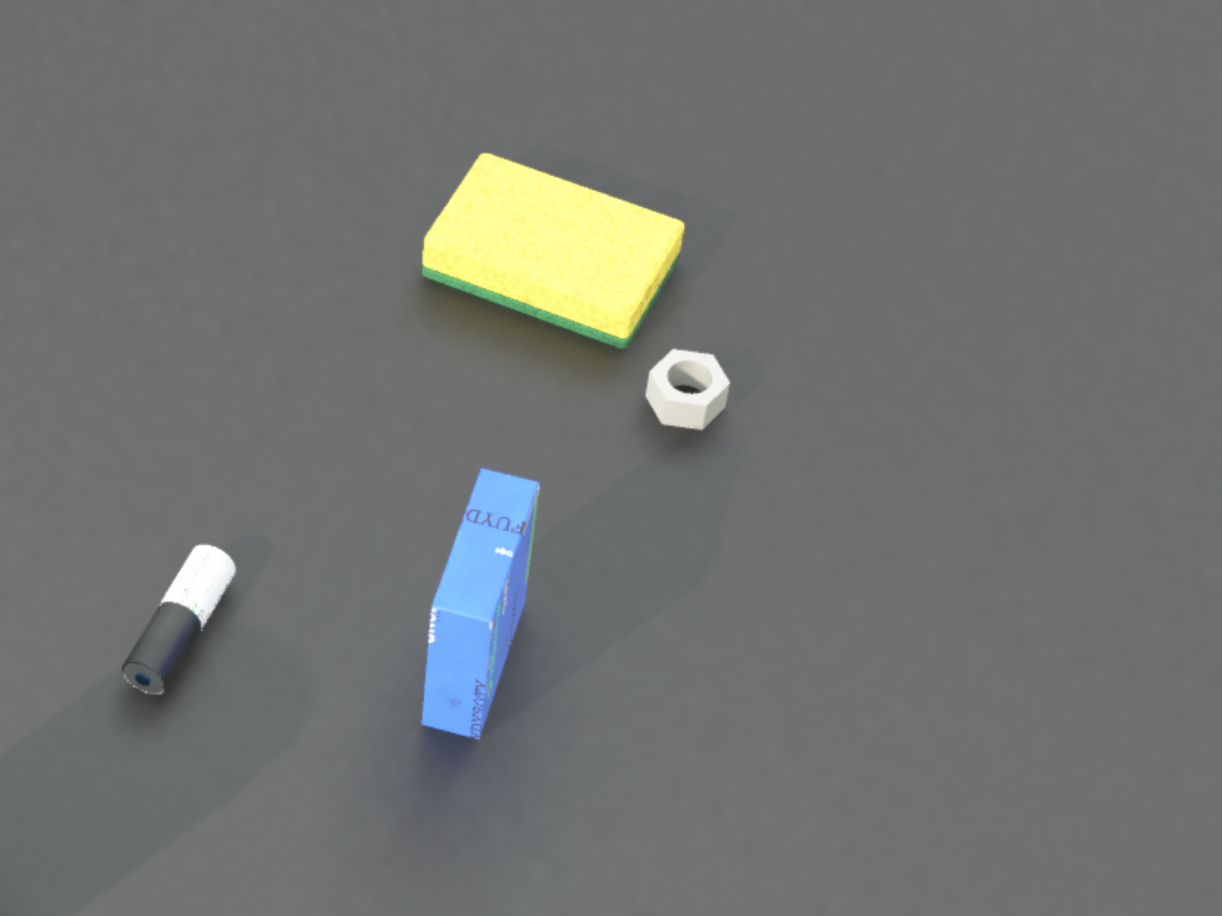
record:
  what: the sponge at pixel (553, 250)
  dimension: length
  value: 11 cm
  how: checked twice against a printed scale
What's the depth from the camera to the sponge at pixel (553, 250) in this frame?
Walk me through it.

Actual size = 11.0 cm (your figure)
Edges: (444, 209), (661, 288)
Size in the image = sqrt((661 - 444)**2 + (288 - 209)**2) = 231 px
Focal length ~ 2780 px
Depth = focal length * actual size / size in the image = 2780 * 11.0 / 231 = 132.4 cm
